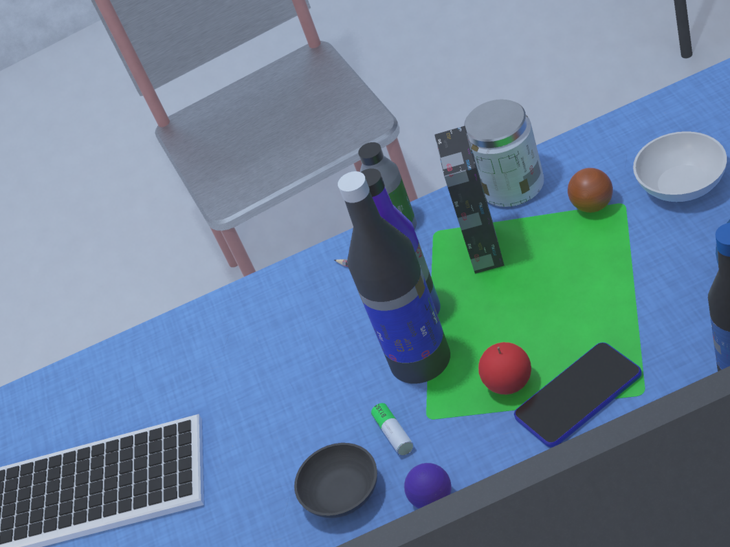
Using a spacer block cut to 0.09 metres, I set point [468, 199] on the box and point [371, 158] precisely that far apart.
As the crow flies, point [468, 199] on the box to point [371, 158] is 0.09 metres.
